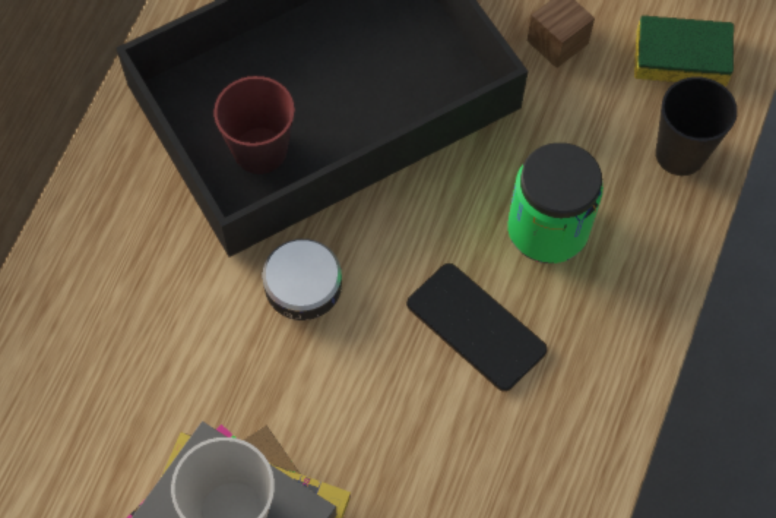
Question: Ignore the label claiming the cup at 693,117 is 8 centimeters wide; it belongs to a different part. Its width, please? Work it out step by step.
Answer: Depth ≈ 144.7 cm
Opposite edges: (659, 162), (718, 83)
Span in the image = √((718 − 659)² + (162 − 83)²) = 99 px
Focal length ≈ 1330 px
Physical span = depth × span in the image / focal length = 144.7 × 99 / 1330 = 10.8 cm
